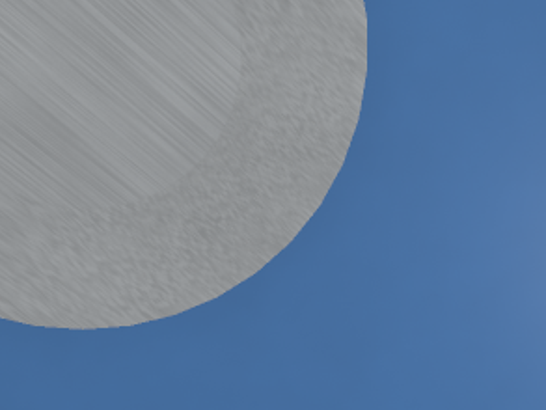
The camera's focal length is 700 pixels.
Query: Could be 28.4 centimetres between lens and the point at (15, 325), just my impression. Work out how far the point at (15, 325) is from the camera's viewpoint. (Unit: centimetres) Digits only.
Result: 27.9
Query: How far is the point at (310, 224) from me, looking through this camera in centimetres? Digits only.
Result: 27.8
